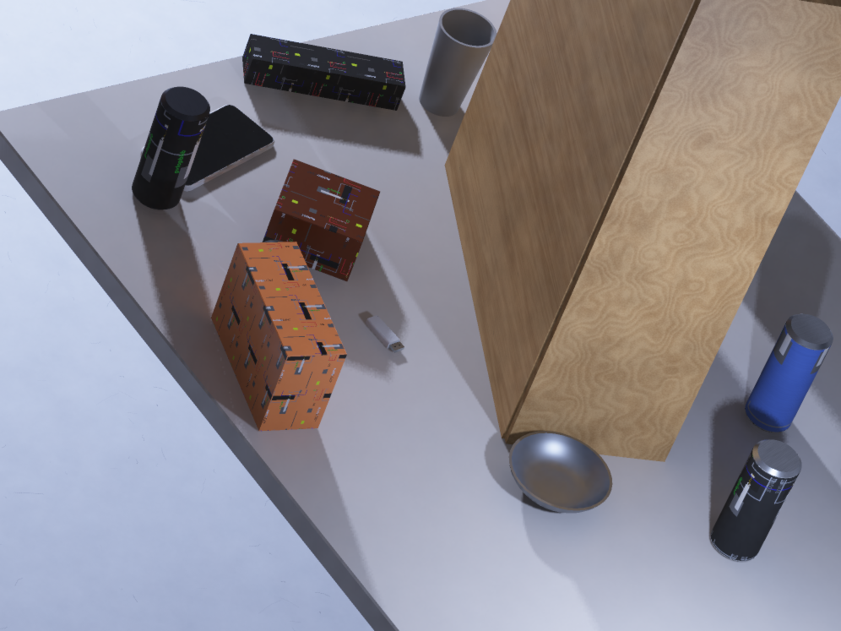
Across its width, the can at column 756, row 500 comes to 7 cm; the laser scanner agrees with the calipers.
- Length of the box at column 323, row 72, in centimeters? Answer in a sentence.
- The true length of the box at column 323, row 72, not its pixel size, is 25 cm.
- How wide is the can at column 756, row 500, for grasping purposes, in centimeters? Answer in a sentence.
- The physical width of the can at column 756, row 500 comes out to 7 cm.
